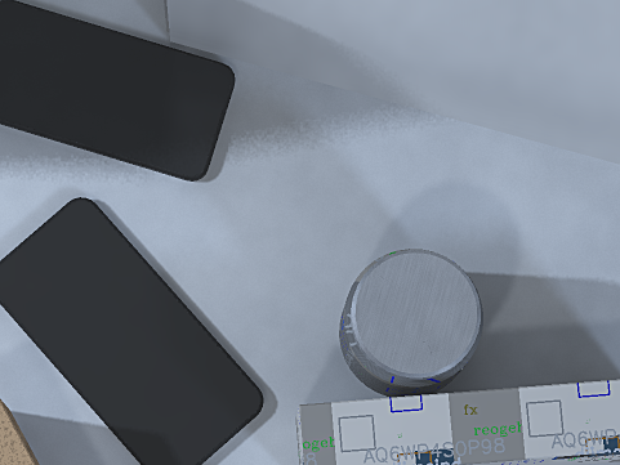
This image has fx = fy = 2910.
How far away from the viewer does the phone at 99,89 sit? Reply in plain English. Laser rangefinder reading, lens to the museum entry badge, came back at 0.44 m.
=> Along the camera's viewing axis, the phone at 99,89 is 1.63 m out.
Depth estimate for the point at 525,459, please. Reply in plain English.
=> The camera is separated from the point at 525,459 by 1.52 m.
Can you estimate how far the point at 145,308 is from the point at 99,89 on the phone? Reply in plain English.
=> The point at 99,89 on the phone and the point at 145,308 are 0.13 m apart.
